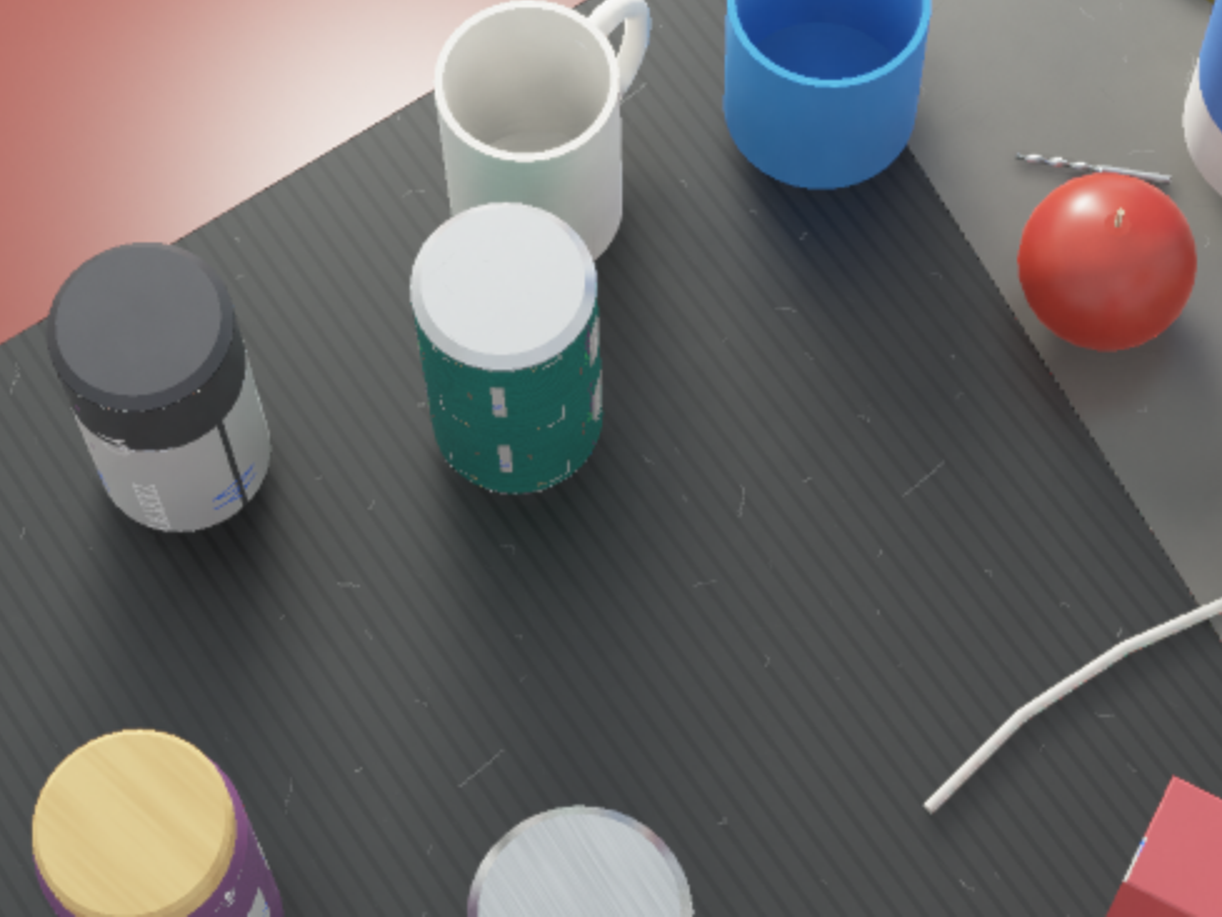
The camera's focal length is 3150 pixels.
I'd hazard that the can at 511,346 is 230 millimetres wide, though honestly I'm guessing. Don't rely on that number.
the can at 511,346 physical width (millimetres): 63
